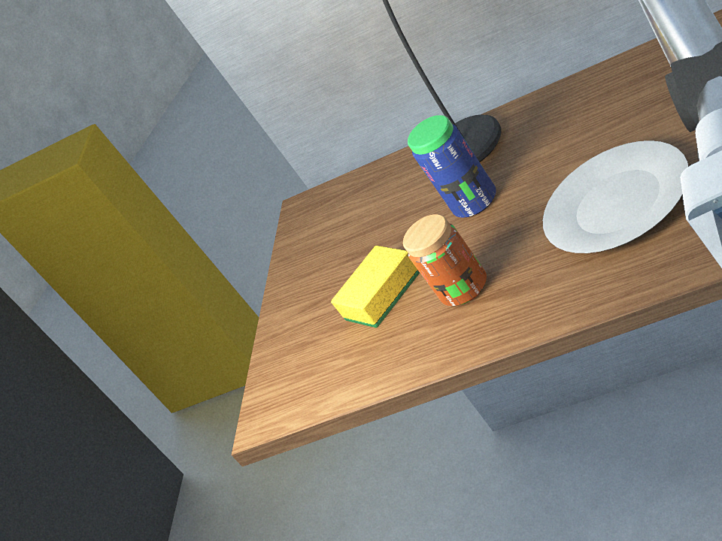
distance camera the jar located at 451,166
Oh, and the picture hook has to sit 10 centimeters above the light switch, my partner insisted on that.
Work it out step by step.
Physical size: about 7.0 cm
Opposite edges: (430, 181), (472, 152)
Size in pixels = sqrt((472 - 430)^2 + (181 - 152)^2) = 51 px
Focal length: about 1380 px
Distance from the camera = focal length * physical size / size in pixels = 1380 * 7.0 / 51 = 189.4 cm
